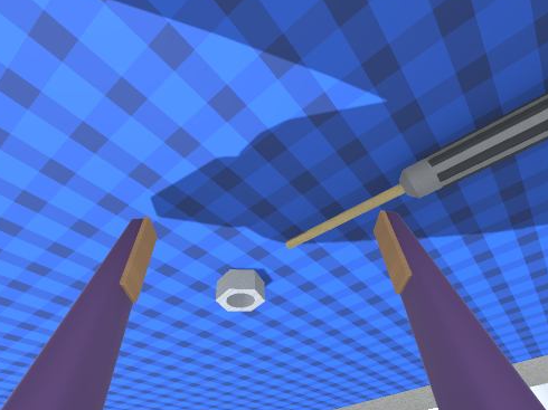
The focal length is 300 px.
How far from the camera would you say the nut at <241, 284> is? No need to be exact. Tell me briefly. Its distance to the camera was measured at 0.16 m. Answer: It's 0.16 m away.
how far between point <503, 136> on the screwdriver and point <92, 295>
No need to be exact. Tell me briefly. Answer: It comes to 0.14 m.
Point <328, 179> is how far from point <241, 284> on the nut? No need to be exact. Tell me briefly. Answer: 0.07 m
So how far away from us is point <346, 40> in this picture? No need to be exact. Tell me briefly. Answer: 0.09 m from the camera.
